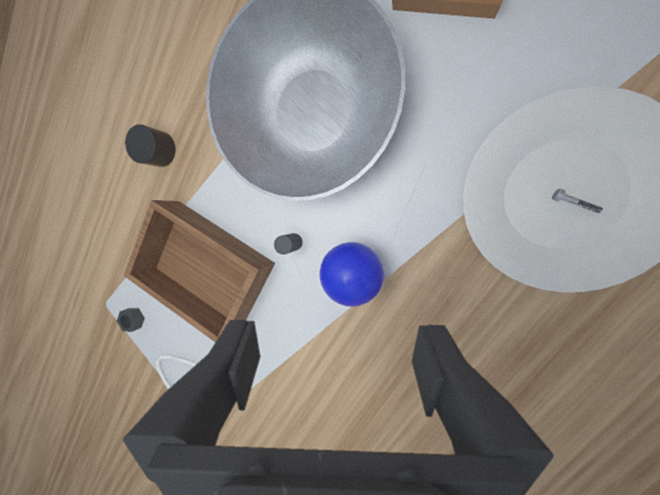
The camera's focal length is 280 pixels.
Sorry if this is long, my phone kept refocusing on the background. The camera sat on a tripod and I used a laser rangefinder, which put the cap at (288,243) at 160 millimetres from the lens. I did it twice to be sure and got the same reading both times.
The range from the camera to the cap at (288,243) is 160 millimetres.
